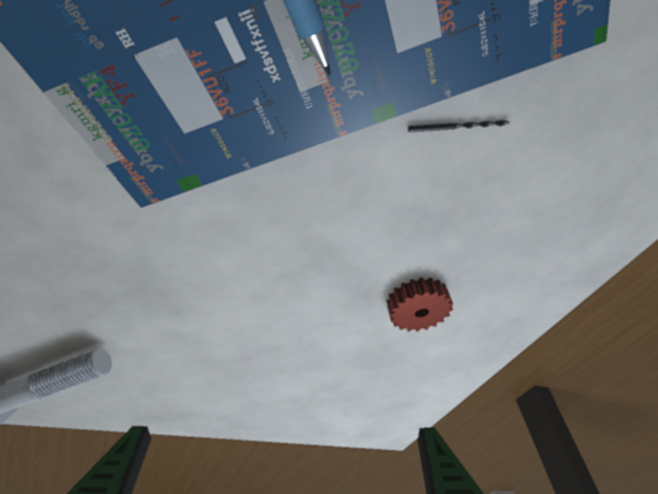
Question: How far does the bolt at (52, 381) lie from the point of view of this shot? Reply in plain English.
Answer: Seen from the camera, the bolt at (52, 381) lies at a depth of 33.9 cm.

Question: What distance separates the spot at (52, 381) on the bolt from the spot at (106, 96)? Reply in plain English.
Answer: The 3D distance between the spot at (52, 381) on the bolt and the spot at (106, 96) comes to 23 cm.

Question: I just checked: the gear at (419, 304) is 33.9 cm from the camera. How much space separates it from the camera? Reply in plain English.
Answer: The camera is separated from the gear at (419, 304) by 33.9 cm.

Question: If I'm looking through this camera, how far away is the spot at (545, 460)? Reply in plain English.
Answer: Seen from the camera, the spot at (545, 460) lies at a depth of 191.6 cm.

